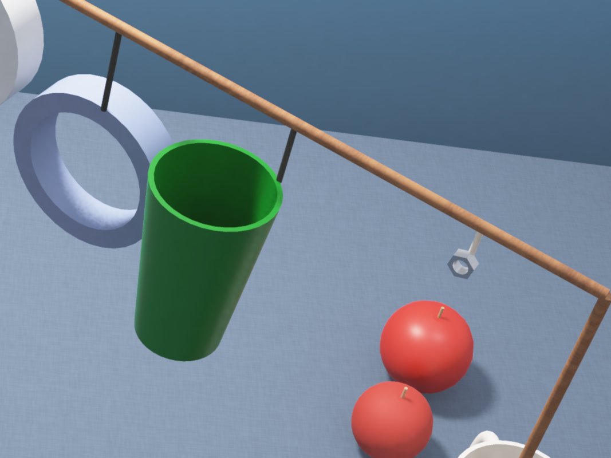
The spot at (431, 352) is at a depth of 1253 mm.
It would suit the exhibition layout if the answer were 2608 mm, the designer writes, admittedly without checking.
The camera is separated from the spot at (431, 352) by 1253 mm.
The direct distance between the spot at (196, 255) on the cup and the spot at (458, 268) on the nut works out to 134 mm.
